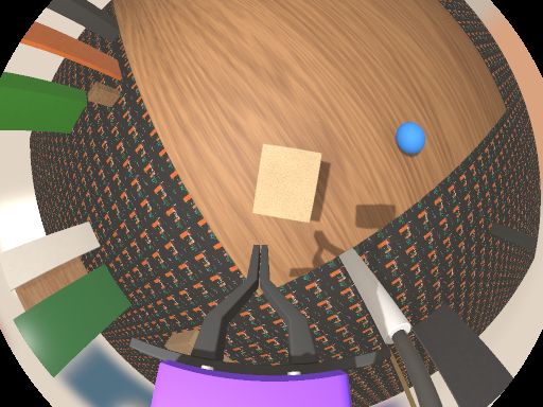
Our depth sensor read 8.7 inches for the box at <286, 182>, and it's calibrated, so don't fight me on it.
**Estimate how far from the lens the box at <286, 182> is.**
8.7 inches

